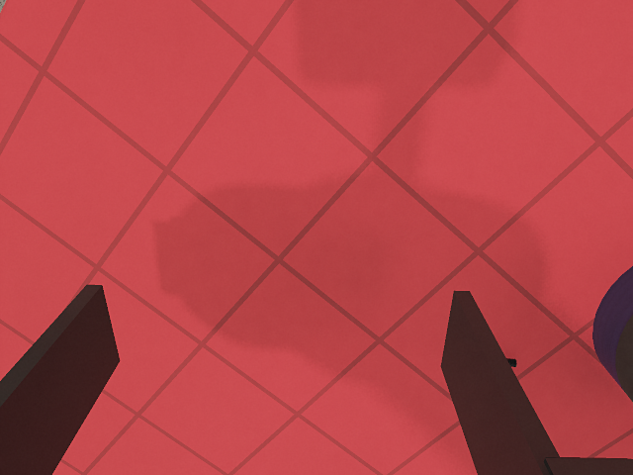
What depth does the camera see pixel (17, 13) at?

0.134 m.

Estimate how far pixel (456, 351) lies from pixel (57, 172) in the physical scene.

0.138 m.

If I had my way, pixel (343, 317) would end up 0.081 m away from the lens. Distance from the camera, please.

0.161 m.

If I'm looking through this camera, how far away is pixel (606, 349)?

0.146 m.

